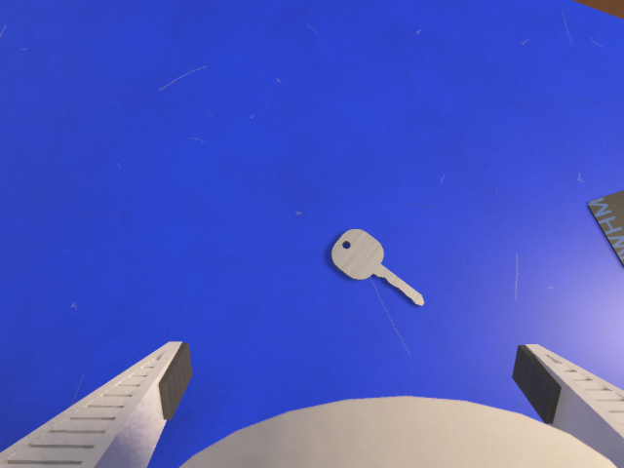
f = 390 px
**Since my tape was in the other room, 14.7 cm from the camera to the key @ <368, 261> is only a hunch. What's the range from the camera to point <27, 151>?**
19.8 cm

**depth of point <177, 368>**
8.8 cm

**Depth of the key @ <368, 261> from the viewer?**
18.4 cm

